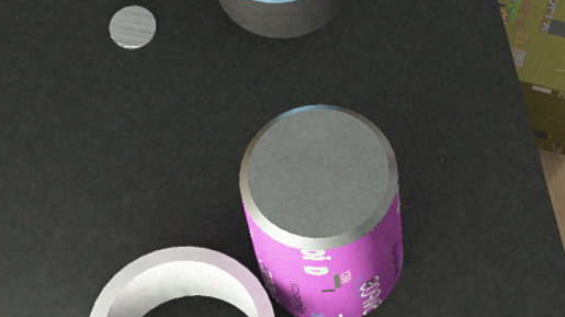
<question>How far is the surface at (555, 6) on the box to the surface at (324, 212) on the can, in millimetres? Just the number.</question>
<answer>242</answer>
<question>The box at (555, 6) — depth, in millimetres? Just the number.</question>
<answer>1099</answer>
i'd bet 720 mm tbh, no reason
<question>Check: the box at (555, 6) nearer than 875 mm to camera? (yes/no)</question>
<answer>No</answer>
